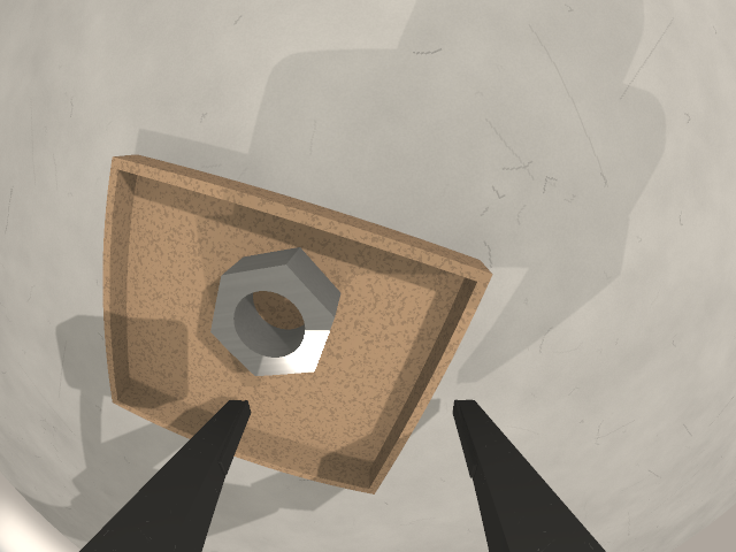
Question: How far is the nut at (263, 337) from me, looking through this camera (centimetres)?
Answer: around 12.4 cm

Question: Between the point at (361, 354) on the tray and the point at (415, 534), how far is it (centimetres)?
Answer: around 15.3 cm

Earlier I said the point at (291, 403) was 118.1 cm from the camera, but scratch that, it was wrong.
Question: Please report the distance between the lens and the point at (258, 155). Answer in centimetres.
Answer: around 11.5 cm

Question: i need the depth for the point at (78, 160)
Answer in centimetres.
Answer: around 11.4 cm

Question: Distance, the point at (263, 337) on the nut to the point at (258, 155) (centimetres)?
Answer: around 6.5 cm

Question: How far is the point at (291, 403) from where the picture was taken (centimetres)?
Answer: around 14.6 cm

